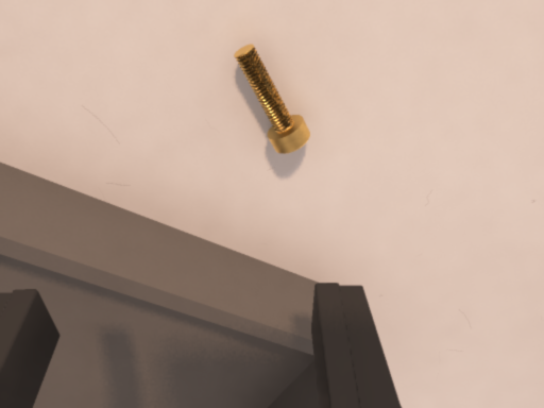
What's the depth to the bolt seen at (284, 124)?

About 129 mm

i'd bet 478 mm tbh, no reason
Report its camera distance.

About 129 mm

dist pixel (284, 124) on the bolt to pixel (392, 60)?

About 34 mm

